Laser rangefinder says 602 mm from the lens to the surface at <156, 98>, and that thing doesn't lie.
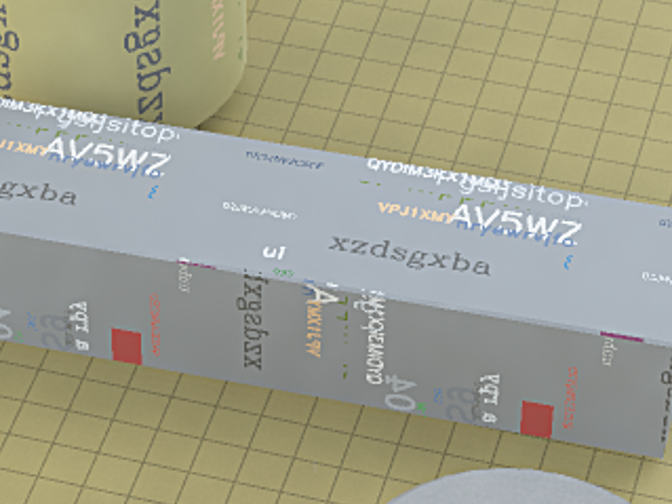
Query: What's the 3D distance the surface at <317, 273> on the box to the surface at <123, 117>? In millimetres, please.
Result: 69 mm
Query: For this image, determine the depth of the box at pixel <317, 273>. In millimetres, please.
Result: 551 mm
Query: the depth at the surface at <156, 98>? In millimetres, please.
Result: 602 mm
